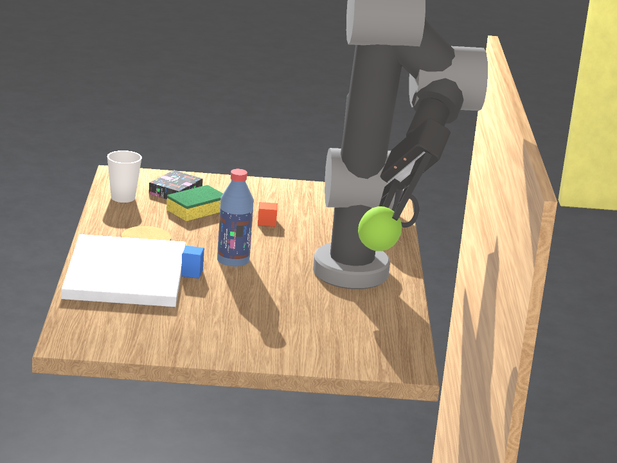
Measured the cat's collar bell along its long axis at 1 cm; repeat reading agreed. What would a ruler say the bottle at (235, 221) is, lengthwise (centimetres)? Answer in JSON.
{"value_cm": 18}
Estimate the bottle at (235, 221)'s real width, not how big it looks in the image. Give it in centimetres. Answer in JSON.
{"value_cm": 6}
